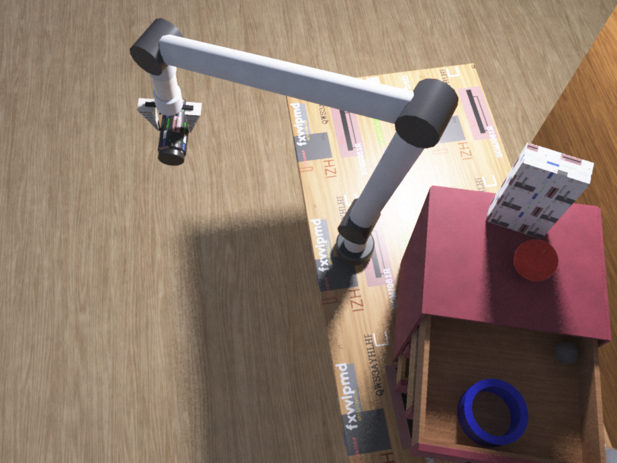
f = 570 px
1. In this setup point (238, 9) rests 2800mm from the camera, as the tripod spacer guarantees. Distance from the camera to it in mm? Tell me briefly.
The range from the camera to point (238, 9) is 2800mm.
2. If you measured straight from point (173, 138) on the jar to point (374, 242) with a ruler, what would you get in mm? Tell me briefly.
Point (173, 138) on the jar and point (374, 242) are 523mm apart.
